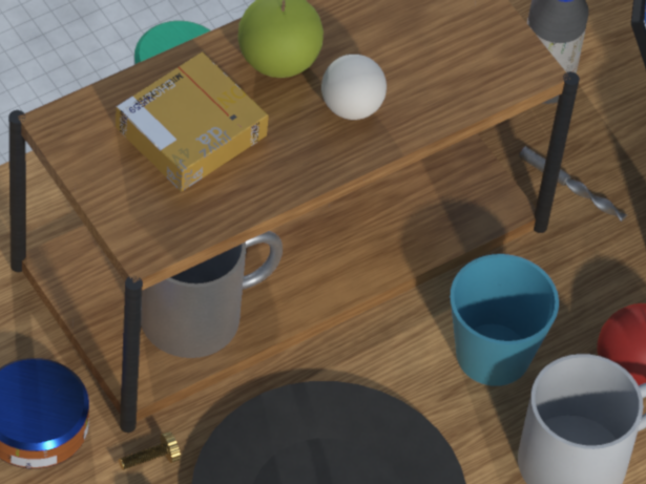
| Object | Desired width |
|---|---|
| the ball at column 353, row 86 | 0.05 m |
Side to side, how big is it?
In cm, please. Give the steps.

Depth ≈ 257.9 cm
Edges: (321, 87), (386, 87)
Span in the image = 386 − 321 = 65 px
Focal length ≈ 3440 px
True span = depth × span in the image ÷ focal length = 257.9 × 65 ÷ 3440 = 4.9 cm
